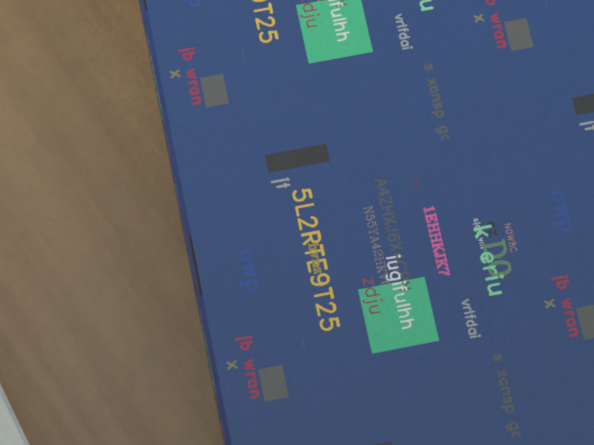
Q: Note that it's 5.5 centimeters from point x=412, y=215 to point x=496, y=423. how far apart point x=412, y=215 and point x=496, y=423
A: 5.5 centimeters
